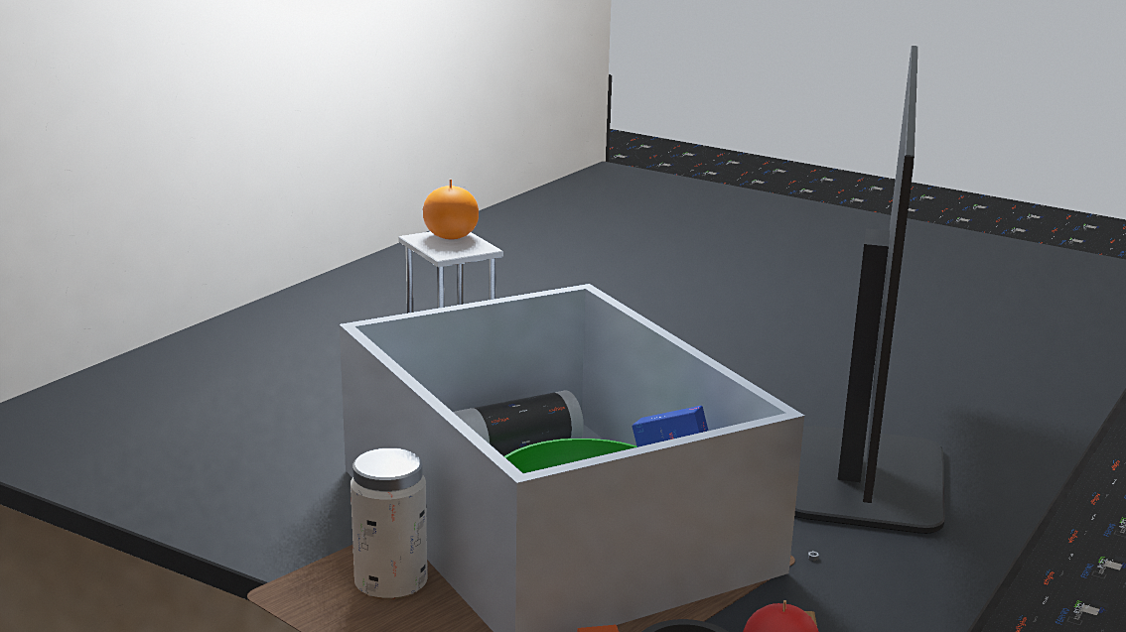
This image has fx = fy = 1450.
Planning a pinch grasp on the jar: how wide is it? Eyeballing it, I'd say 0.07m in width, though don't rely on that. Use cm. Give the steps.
Distance ≈ 131.4 cm
Edges: (352, 525), (426, 523)
Size in pixels = sqrt((426 - 352)^2 + (525 - 523)^2) = 74 px
Actual size = distance * size in pixels / focal length = 131.4 * 74 / 1450 = 6.7 cm
